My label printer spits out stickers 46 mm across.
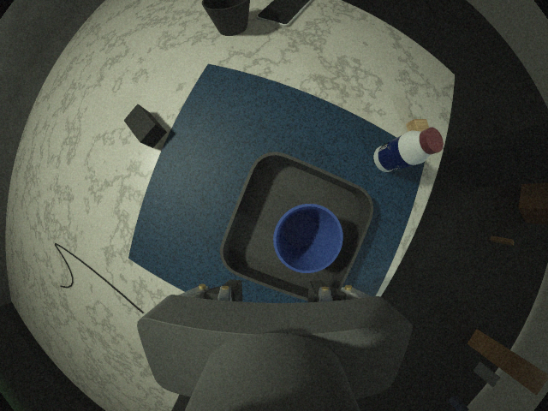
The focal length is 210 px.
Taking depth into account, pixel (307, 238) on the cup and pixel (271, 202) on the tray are 73 mm apart.
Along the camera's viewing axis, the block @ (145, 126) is 259 mm out.
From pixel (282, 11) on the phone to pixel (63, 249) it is 723 mm.
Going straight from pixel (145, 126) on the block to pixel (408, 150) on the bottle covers 370 mm.
